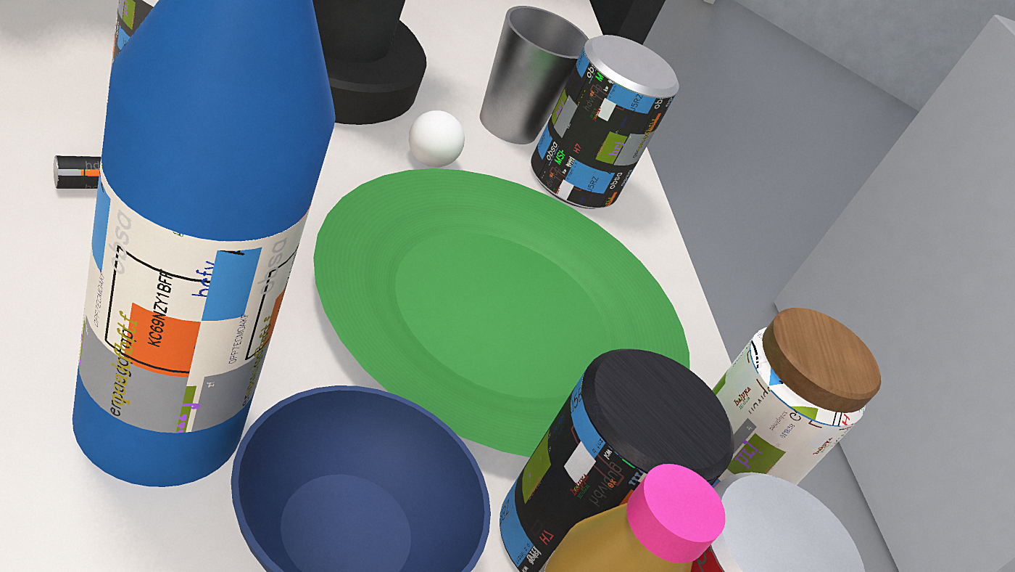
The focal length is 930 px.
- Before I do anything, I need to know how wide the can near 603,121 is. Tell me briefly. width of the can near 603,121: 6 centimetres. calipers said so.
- For the can near 603,121, the width is 6 centimetres.
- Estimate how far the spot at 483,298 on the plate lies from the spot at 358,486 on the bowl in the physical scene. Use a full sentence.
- A straight line from the spot at 358,486 on the bowl to the spot at 483,298 on the plate would be 14 centimetres long.
